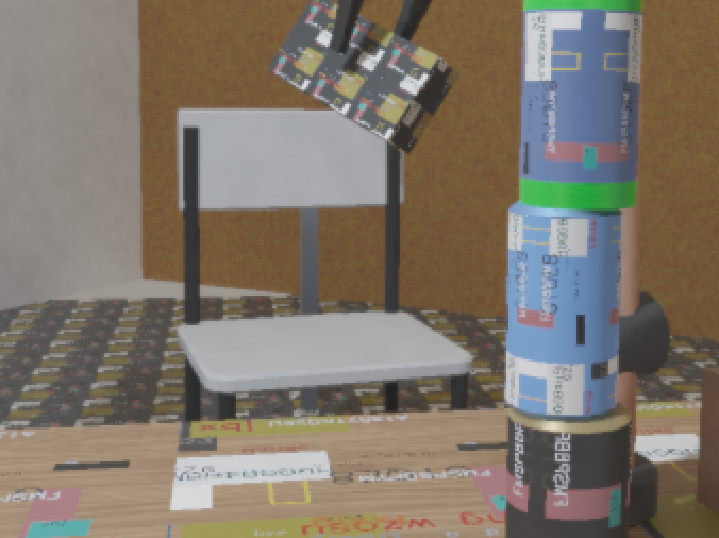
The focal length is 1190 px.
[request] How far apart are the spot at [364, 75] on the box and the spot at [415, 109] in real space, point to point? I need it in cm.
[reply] 6.1 cm
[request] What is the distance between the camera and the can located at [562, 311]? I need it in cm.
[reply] 66.2 cm
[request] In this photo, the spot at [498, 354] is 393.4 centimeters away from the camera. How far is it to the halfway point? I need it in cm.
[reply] 196.7 cm
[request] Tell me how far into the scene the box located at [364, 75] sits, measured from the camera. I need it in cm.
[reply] 105.6 cm
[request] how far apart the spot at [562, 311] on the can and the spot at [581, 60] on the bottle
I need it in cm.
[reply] 14.1 cm
